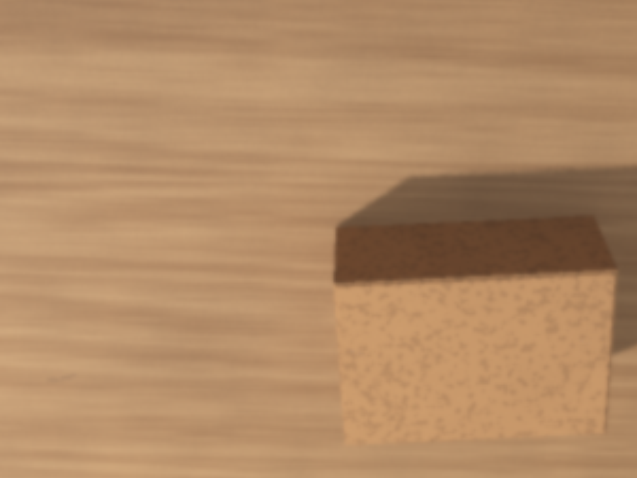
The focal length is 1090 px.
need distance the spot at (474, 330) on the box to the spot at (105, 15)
0.105 meters

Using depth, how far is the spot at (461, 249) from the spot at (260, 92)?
0.057 meters

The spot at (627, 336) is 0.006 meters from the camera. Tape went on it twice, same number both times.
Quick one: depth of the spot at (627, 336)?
I think there's been a mix-up: it looks like 0.272 meters, not 0.006 meters.

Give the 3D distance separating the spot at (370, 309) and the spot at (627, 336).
0.076 meters

